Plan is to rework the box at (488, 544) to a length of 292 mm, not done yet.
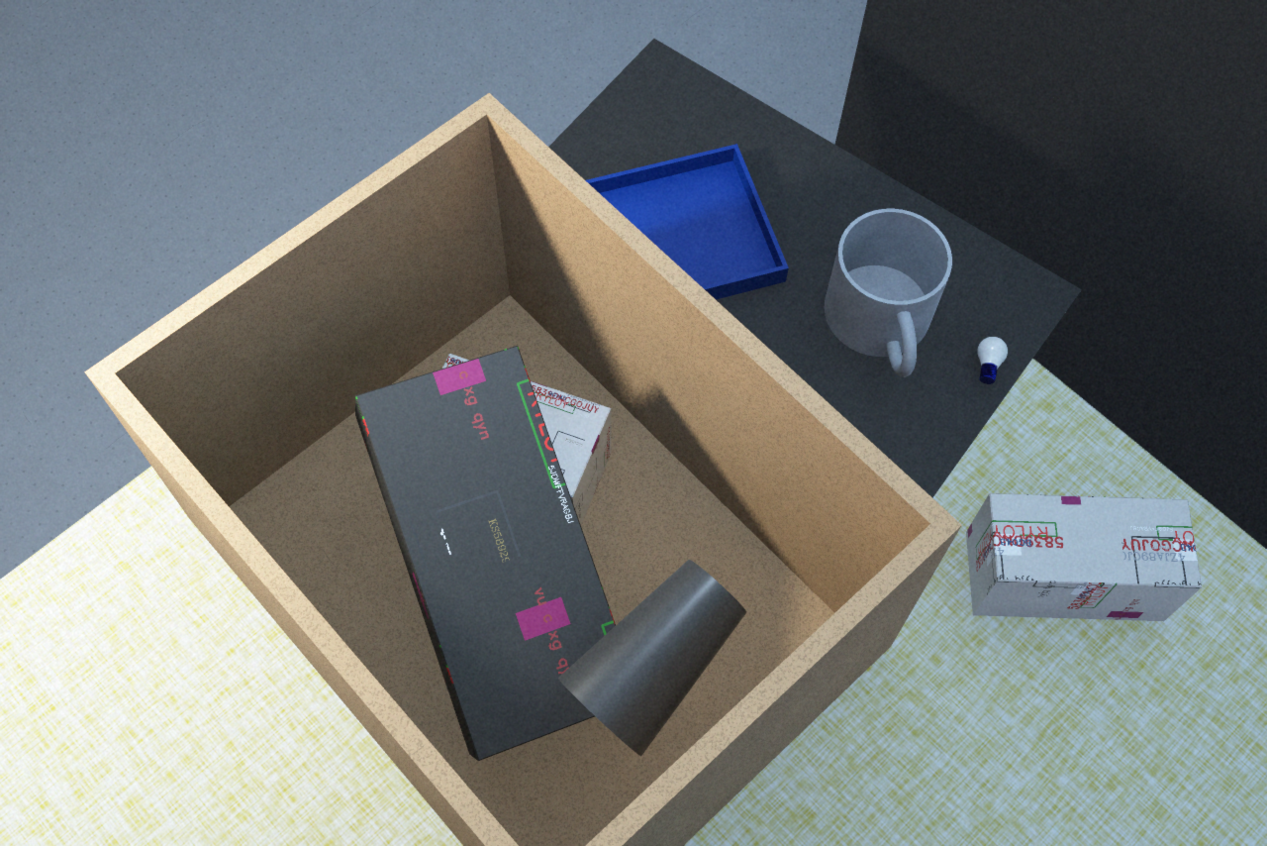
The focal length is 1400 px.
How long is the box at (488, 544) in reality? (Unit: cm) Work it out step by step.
Depth ≈ 86.6 cm
Endpoints: (435, 371), (556, 730)
Apparent size = √((556 - 435)² + (730 - 371)²) = 379 px
Actual size = depth · apparent size / focal length = 86.6 · 379 / 1400 = 23.4 cm
